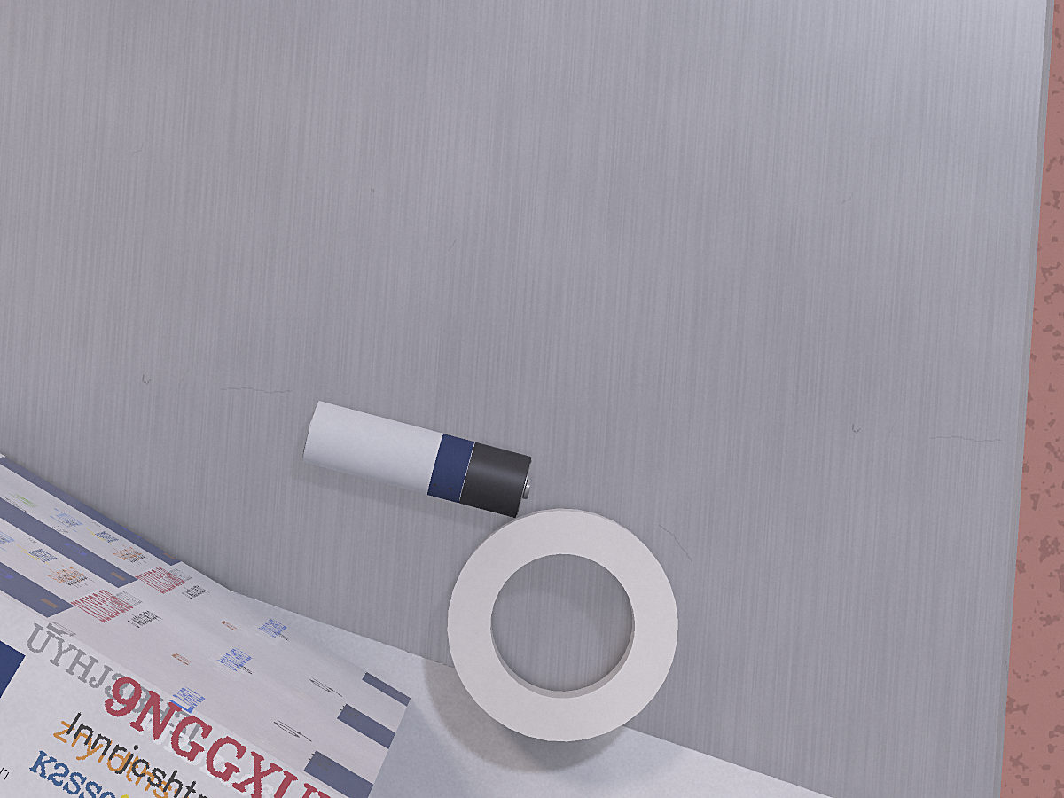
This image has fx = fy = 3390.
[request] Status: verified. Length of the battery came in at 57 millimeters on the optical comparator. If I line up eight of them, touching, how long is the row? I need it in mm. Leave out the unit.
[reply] 456
